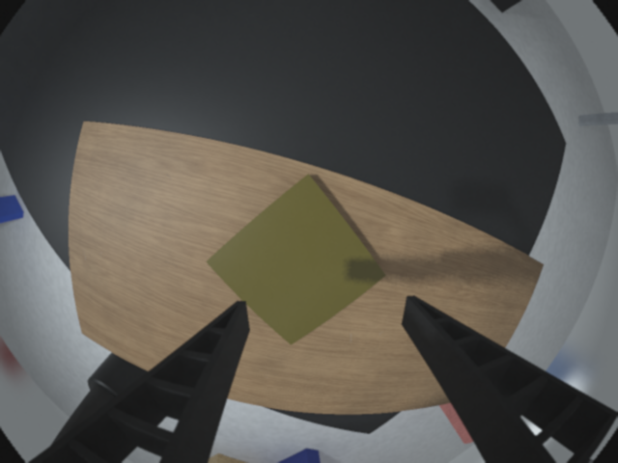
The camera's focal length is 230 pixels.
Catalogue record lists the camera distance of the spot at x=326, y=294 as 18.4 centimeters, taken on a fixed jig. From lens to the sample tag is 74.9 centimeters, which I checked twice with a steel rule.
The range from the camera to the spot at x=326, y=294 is 18.4 centimeters.
